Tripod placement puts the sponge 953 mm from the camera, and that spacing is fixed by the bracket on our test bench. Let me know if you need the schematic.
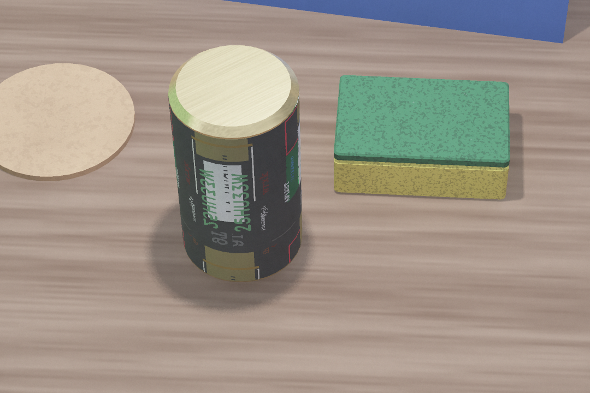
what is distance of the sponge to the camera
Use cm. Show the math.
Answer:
Distance from the camera ≈ 95.3 cm (given)
There's nothing to calculate: the depth is 95.3 cm.
